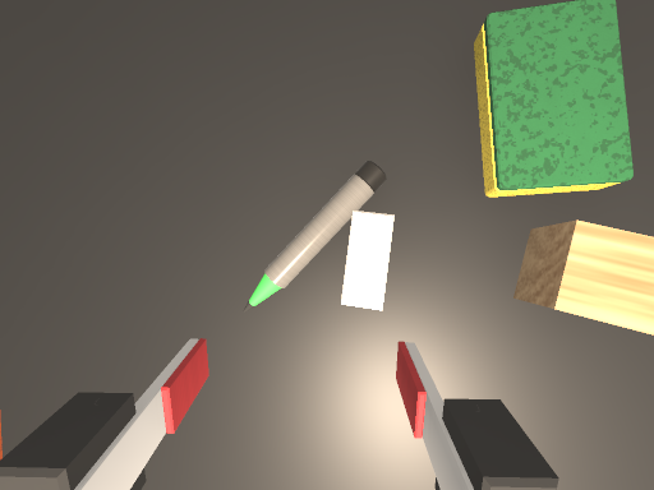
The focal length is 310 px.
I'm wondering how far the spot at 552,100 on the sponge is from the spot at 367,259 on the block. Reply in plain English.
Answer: They're about 0.137 m apart.
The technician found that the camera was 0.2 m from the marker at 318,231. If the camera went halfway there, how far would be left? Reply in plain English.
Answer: Going by the figure you gave, it's 0.1 m.
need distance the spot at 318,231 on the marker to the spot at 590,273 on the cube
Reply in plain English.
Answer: It comes to 0.143 m.
